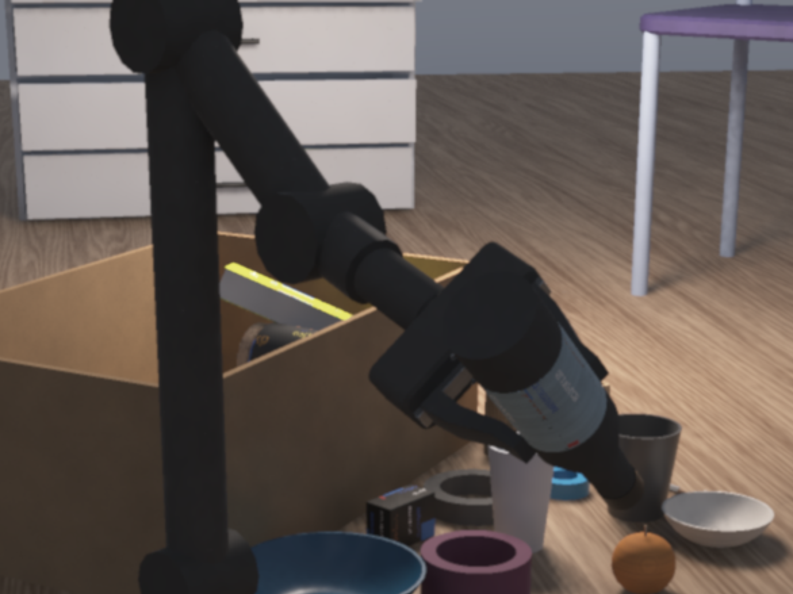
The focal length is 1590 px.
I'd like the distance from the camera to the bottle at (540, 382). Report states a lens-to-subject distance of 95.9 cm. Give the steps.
Depth = 95.9 cm, as given
There's nothing to calculate: the depth is 95.9 cm.
